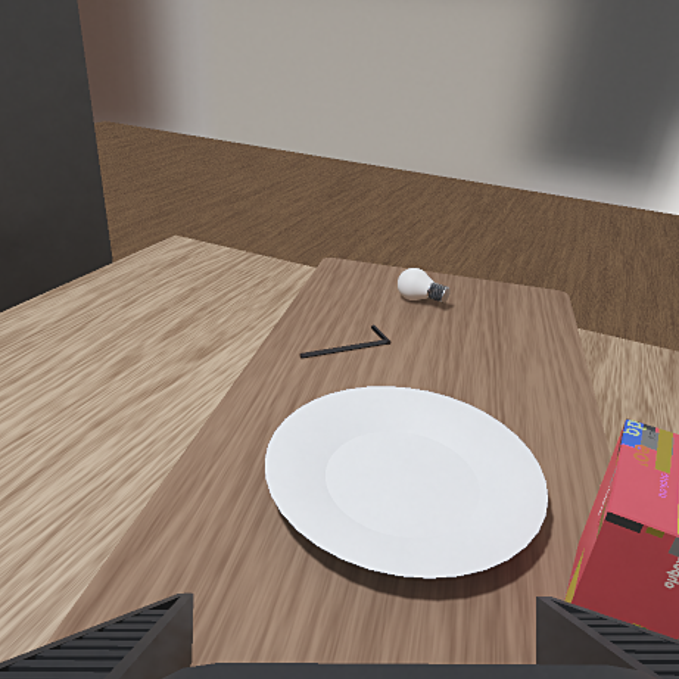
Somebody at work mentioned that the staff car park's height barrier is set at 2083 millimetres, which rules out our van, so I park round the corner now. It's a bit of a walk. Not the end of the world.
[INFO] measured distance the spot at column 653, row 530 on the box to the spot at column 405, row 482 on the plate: 157 millimetres
